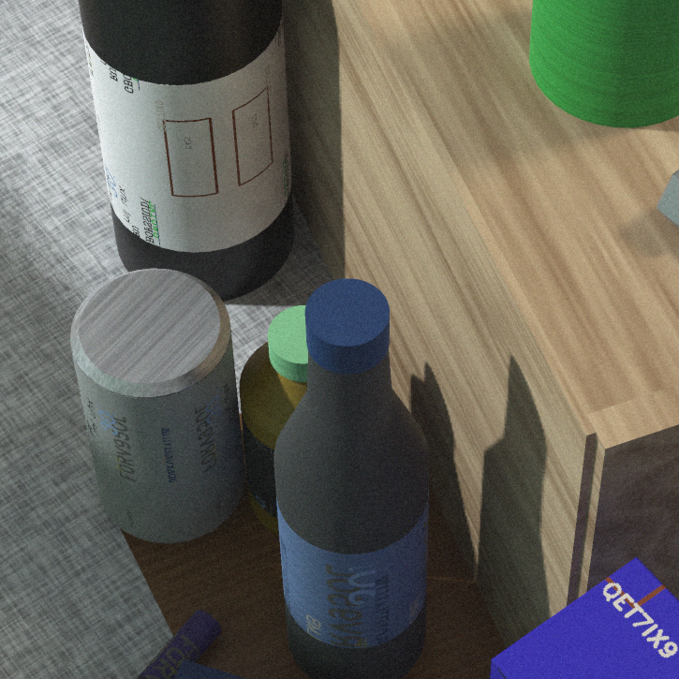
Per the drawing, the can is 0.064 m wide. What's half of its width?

0.032 m.

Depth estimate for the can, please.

0.917 m.

